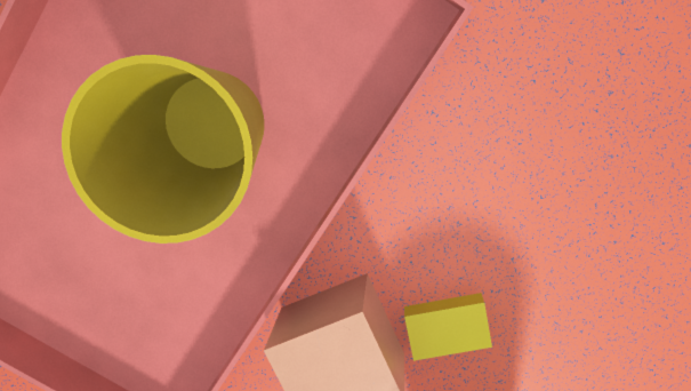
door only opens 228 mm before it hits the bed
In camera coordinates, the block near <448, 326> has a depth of 348 mm.
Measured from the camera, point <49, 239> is 364 mm away.
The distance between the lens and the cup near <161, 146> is 333 mm.
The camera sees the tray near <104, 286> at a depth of 368 mm.
